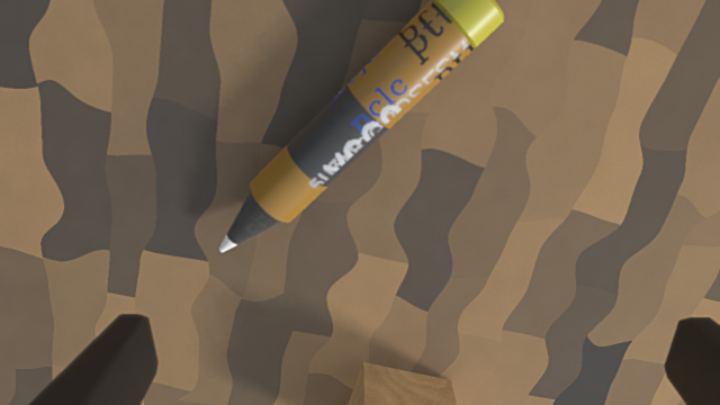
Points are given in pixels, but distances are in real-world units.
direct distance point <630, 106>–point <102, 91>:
171 millimetres.
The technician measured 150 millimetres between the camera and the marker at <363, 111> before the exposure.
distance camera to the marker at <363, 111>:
150 millimetres.
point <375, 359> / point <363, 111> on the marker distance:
113 millimetres.
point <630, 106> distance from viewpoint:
170 millimetres.
